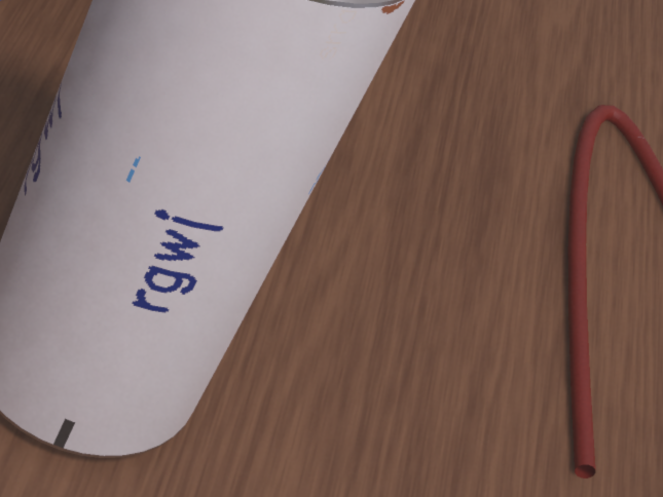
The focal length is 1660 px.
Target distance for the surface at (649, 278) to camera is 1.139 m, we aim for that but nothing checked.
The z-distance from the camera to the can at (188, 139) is 0.294 m.
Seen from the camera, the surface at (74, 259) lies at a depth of 0.319 m.
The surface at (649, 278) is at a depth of 0.486 m.
